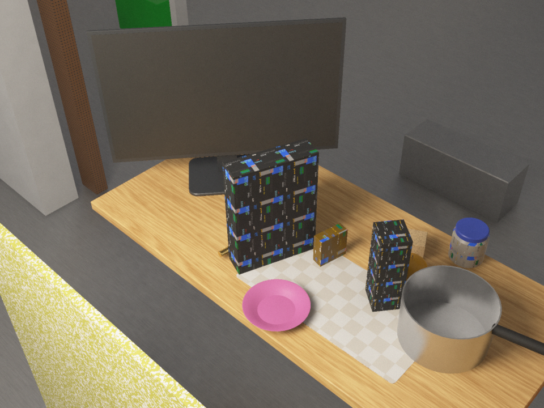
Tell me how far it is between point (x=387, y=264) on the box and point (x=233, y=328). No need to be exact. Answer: 1.3 m
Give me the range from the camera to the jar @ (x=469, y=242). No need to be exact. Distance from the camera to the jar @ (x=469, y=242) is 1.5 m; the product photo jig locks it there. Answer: 1.5 m
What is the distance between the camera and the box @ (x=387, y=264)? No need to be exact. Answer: 1.4 m
